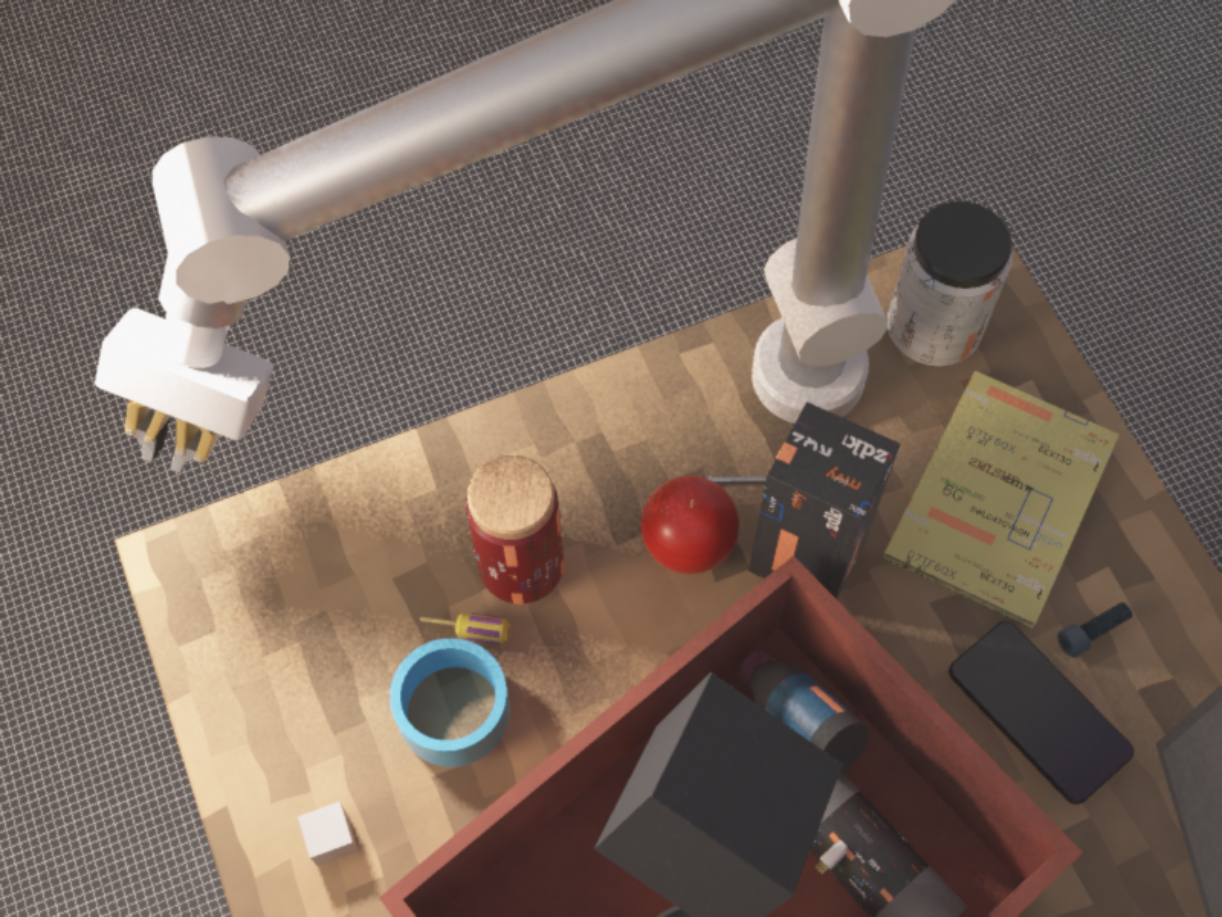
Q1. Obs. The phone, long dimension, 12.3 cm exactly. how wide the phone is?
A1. 5.8 cm wide.

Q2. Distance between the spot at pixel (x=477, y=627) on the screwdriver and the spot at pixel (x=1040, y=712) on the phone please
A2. 38.5 cm

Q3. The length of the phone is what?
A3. 12.3 cm.

